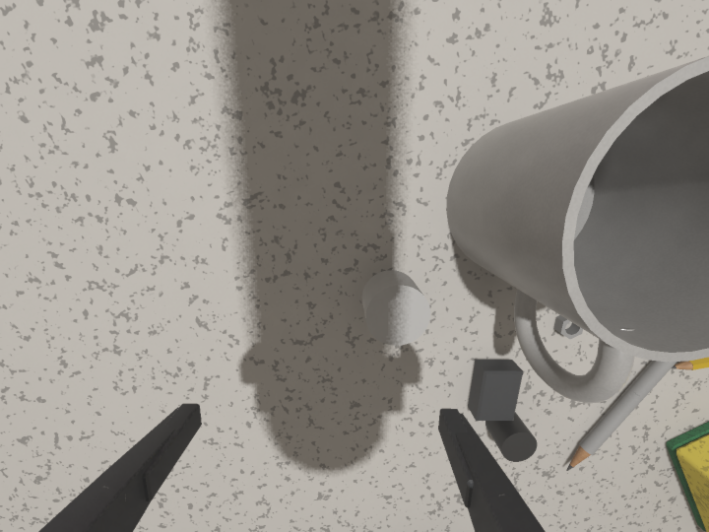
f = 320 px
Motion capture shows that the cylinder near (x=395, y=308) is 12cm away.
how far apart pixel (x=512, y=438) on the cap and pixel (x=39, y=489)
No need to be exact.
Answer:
23cm
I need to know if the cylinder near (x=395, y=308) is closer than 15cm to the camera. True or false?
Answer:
True
